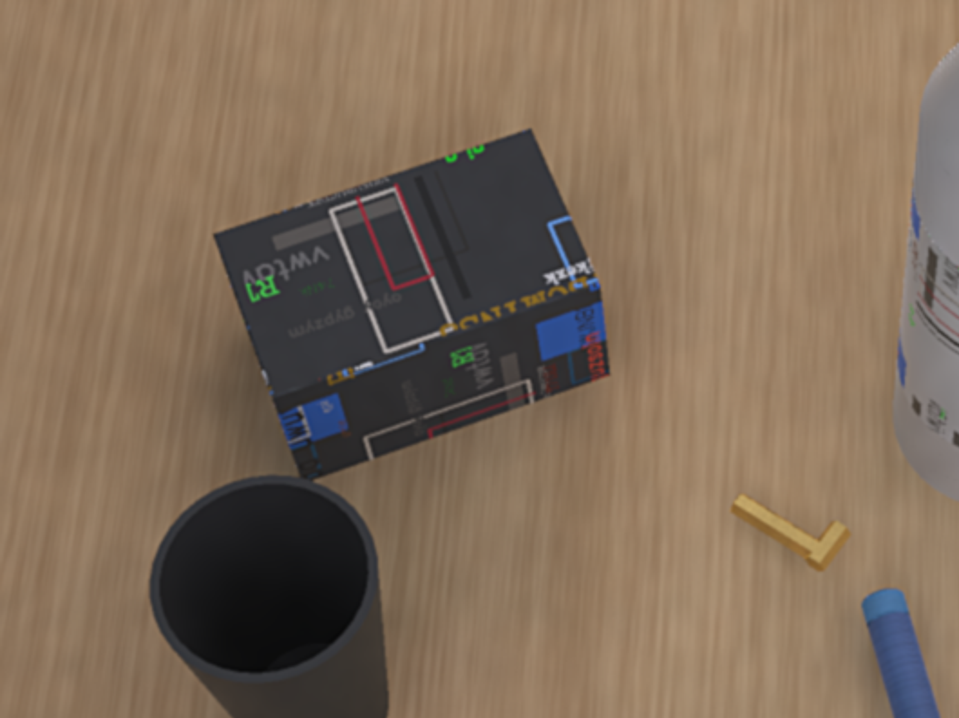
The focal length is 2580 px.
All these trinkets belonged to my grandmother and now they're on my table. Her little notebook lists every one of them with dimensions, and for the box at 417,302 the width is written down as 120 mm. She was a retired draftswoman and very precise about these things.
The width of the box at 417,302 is 120 mm.
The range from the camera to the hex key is 933 mm.
